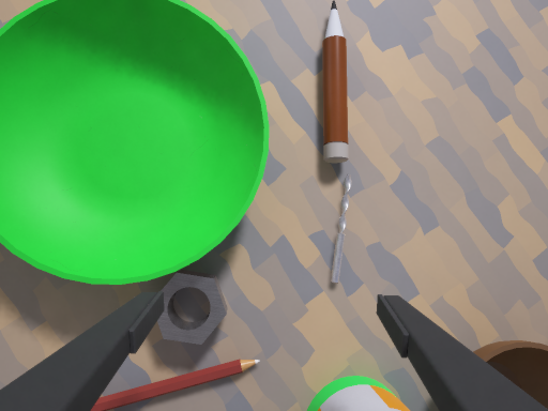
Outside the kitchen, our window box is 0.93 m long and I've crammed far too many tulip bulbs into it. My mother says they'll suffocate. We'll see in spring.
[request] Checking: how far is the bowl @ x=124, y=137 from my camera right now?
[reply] 0.237 m
